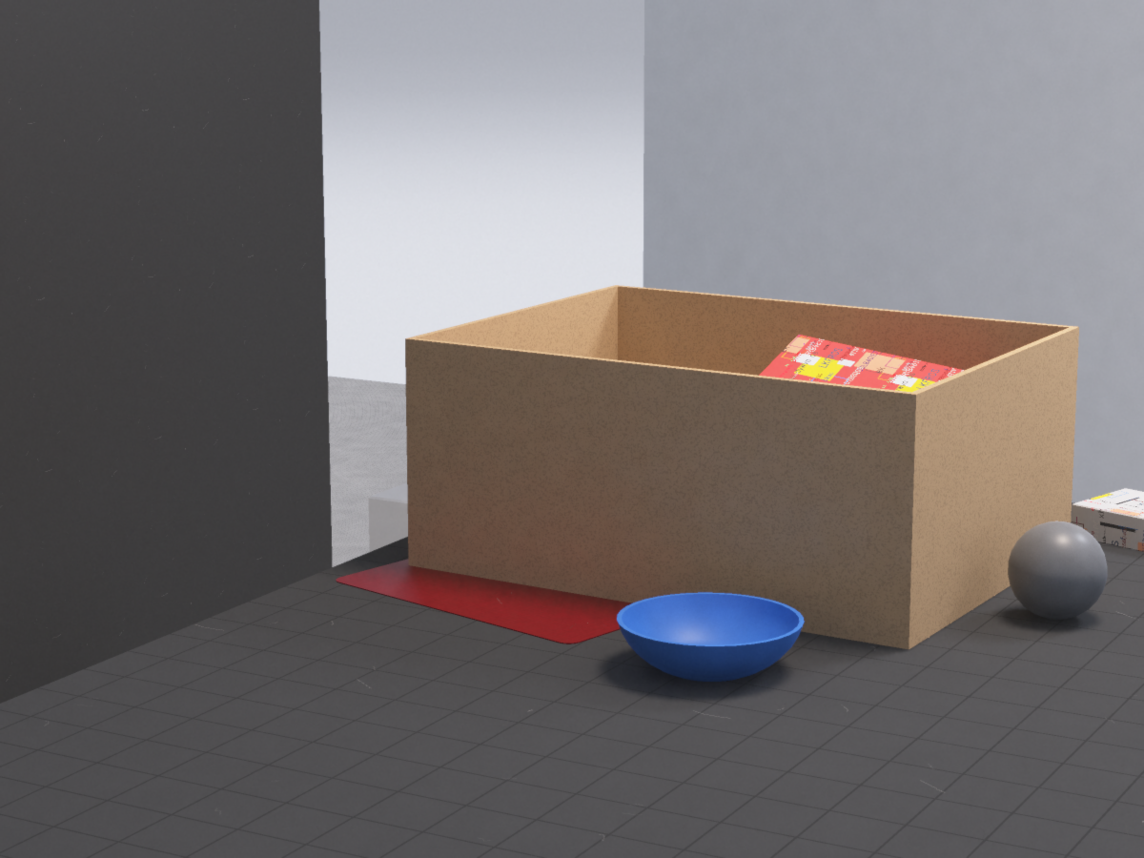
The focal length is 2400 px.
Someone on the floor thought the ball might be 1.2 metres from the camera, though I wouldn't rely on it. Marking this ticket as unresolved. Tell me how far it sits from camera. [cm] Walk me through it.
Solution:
Physical span ≈ 6.6 cm
Endpoints: (1008, 570), (1107, 570)
Apparent span = 1107 - 1008 = 99 px
Distance = focal length · physical span / apparent span = 2400 · 6.6 / 99 = 160.0 cm
